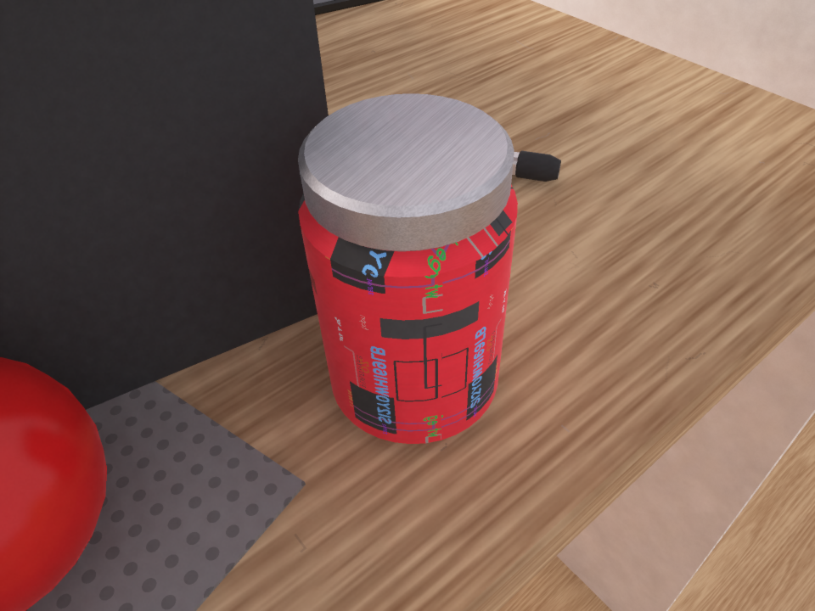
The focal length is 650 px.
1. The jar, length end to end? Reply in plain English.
Approximately 11.7 centimetres.
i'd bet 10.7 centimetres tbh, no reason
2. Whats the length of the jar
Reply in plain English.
11.7 centimetres, roughly.
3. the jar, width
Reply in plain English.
6 centimetres, roughly.
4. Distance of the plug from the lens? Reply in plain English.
33.8 centimetres from the camera.
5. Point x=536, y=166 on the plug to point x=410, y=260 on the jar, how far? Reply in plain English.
About 19 centimetres apart.
